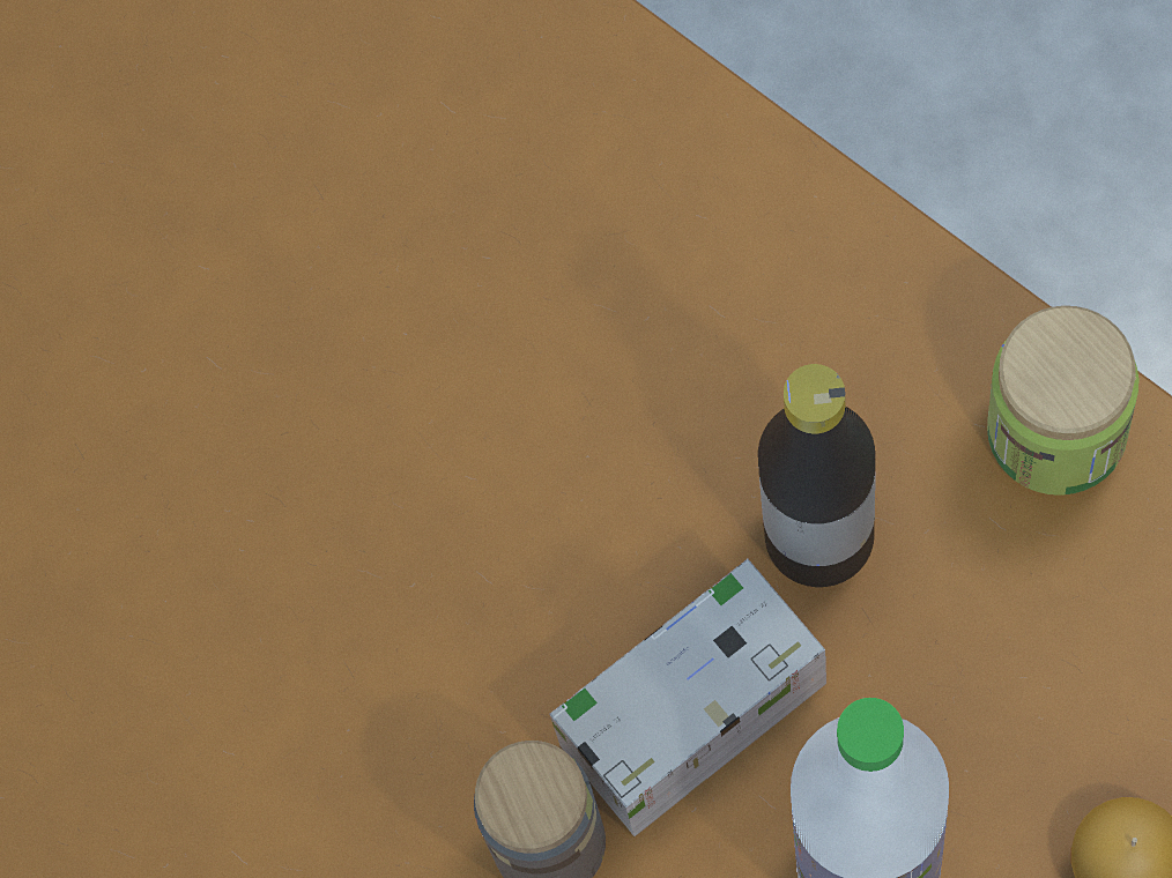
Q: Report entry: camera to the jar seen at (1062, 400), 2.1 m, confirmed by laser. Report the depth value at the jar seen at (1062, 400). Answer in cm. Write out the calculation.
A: Distance from the camera = 210.0 cm (as stated)
There's nothing to calculate: the depth is 210.0 cm.
